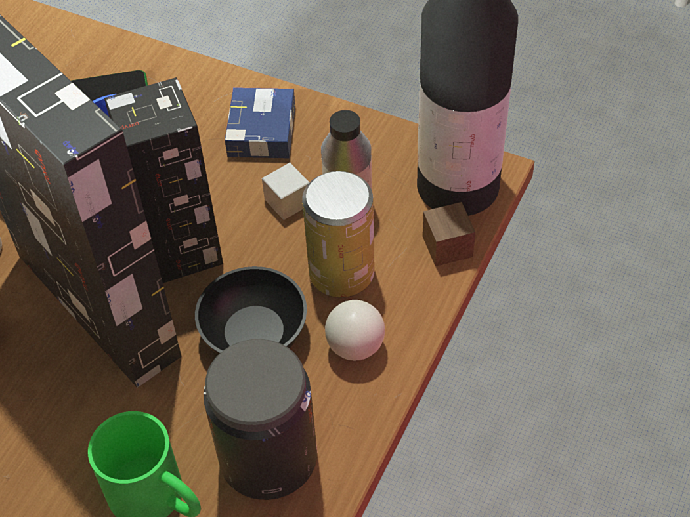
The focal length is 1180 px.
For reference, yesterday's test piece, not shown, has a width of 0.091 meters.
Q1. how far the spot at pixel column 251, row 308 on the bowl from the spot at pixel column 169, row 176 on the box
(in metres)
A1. 0.166 meters.

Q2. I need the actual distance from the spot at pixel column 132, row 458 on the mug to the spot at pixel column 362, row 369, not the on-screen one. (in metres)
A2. 0.228 meters.

